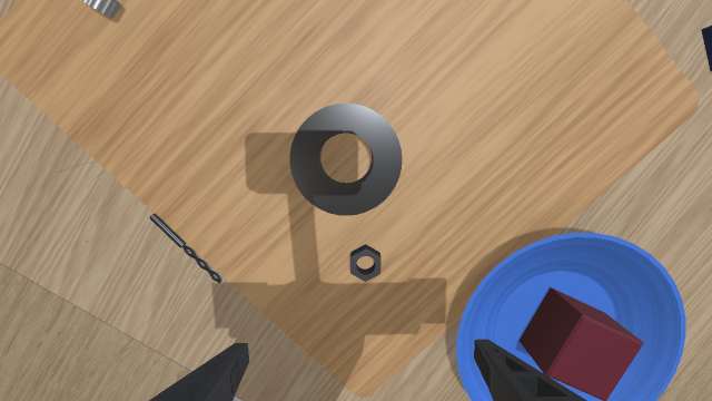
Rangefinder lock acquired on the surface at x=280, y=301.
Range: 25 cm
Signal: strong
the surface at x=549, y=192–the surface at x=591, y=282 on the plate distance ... 6 cm
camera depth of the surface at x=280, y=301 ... 25 cm
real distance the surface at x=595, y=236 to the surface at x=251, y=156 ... 19 cm
